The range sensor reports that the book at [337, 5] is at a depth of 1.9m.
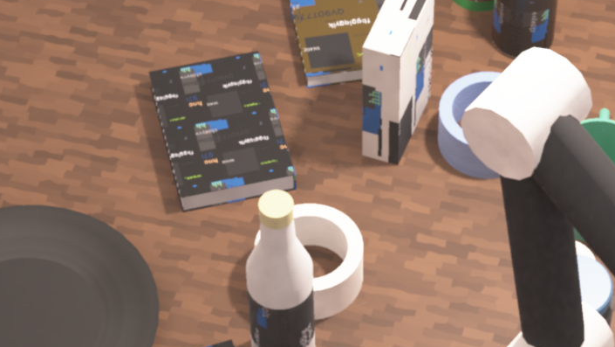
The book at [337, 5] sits 1.9m from the camera.
